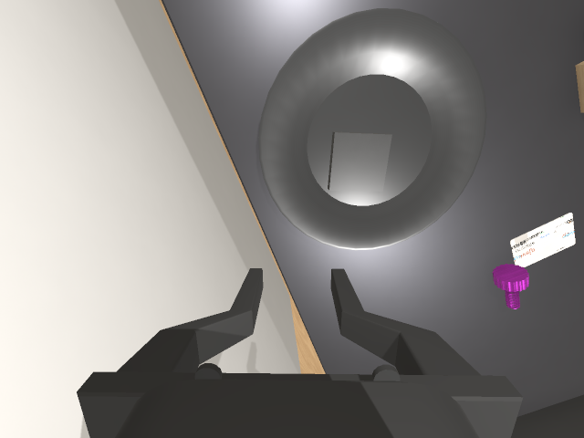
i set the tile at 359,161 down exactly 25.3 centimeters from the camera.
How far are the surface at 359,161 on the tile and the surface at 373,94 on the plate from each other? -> It comes to 5.7 centimeters.
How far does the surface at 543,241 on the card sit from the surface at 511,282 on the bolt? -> Straight line: 6.7 centimeters.
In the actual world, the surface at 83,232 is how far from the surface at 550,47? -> I get 38.6 centimeters.
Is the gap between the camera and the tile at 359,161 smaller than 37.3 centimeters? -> Yep
